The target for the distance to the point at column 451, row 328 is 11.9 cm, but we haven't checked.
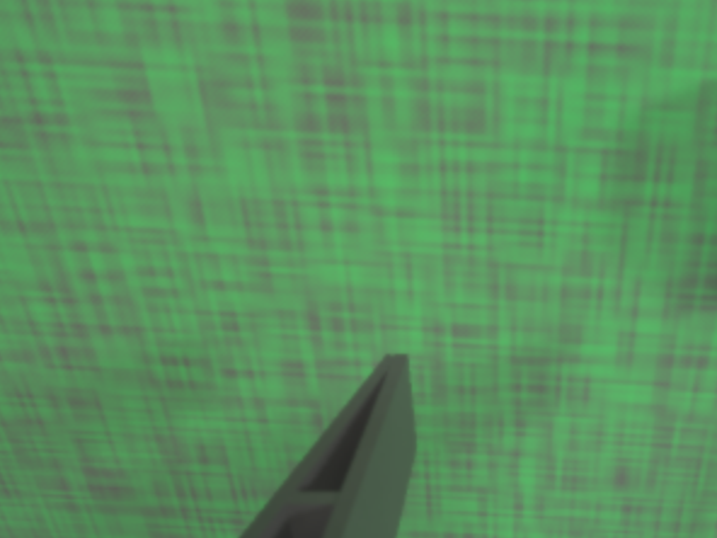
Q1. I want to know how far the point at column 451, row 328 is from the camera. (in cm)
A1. 14.5 cm

